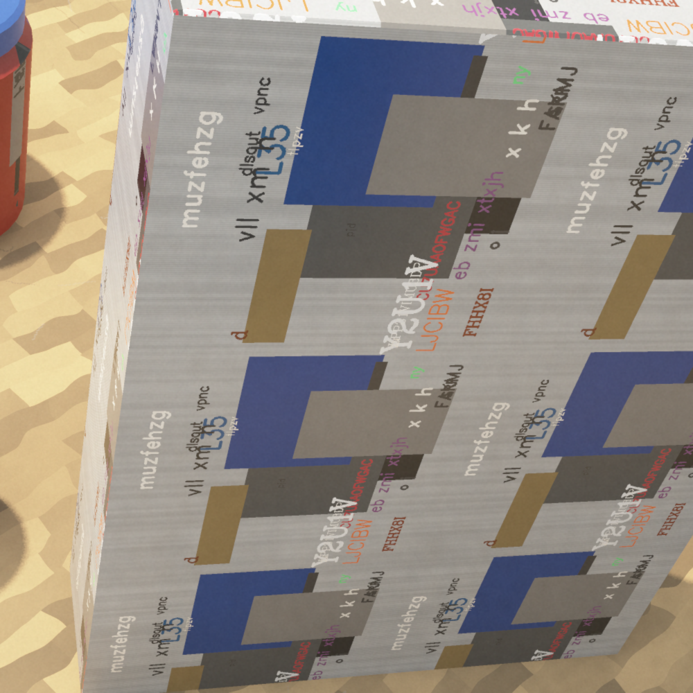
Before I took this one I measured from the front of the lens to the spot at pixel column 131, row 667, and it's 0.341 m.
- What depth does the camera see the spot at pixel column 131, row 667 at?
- 0.341 m.
